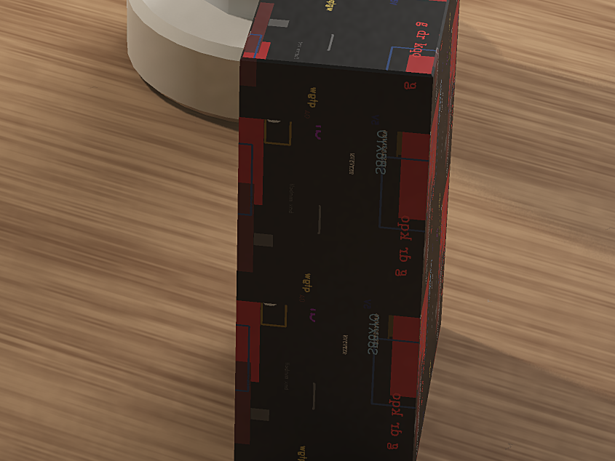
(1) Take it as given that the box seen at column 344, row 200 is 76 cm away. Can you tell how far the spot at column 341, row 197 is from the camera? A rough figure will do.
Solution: 76 cm.
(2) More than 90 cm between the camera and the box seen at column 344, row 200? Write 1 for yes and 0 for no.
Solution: 0
